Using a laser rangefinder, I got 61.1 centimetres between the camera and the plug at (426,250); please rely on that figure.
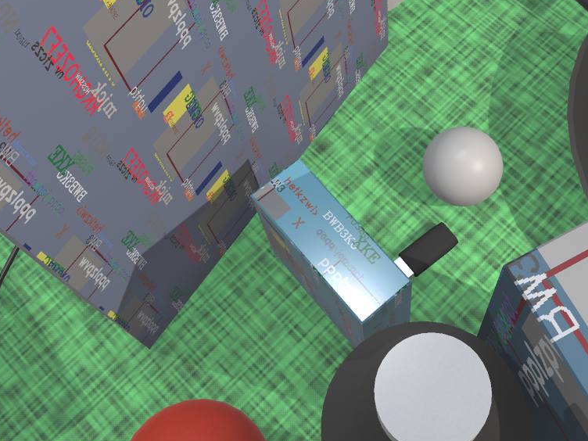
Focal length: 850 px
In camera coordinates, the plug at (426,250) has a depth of 61.1 centimetres.
